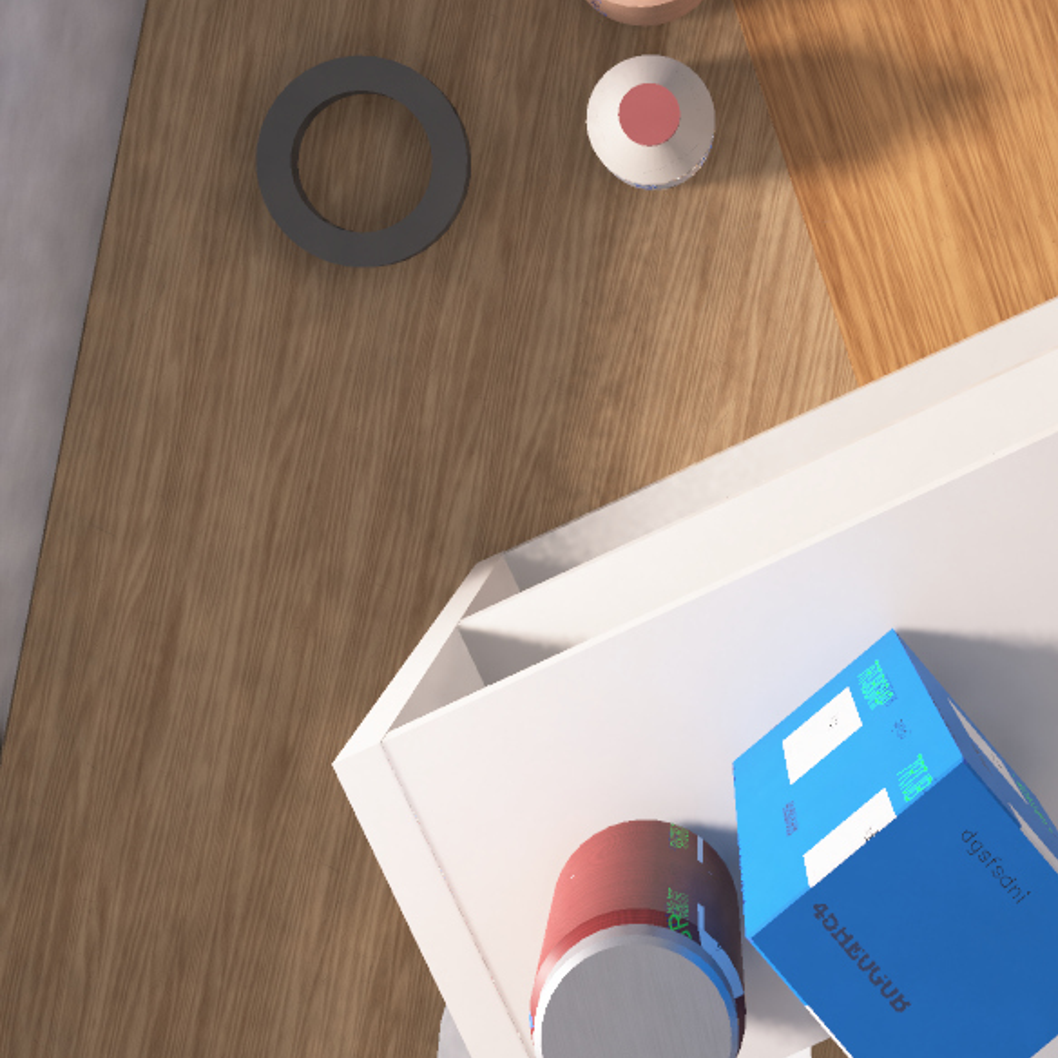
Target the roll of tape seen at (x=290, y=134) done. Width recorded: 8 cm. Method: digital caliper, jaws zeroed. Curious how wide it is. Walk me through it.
Real size ≈ 8.0 cm (from the question)
No estimate is needed, so the answer is 8.0 cm.
